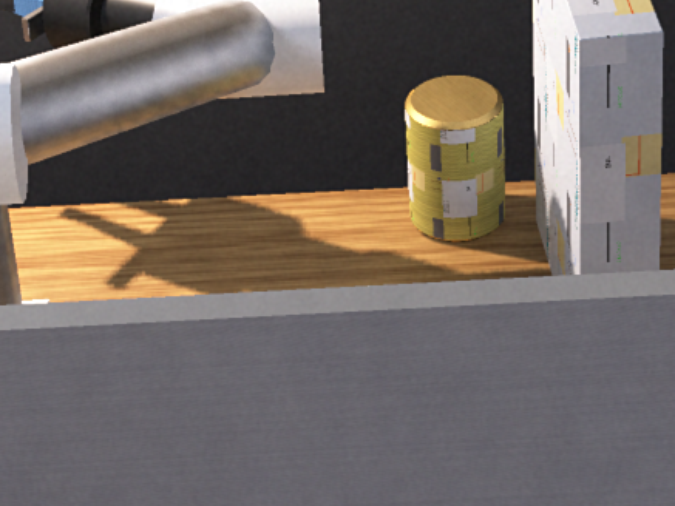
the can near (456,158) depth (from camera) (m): 2.2
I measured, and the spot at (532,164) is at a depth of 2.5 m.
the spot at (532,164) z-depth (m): 2.5
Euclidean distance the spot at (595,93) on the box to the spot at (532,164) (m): 0.7
